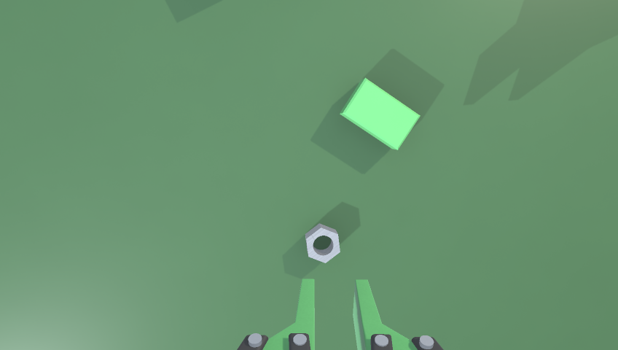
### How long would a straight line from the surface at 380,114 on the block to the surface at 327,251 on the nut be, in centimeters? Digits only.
8.8

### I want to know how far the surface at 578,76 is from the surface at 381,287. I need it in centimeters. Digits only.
18

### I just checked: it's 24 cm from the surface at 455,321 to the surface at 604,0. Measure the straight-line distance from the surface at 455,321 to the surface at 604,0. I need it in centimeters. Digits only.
24

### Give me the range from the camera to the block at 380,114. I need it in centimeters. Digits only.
23.2

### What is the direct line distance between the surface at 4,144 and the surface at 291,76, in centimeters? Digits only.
18.2

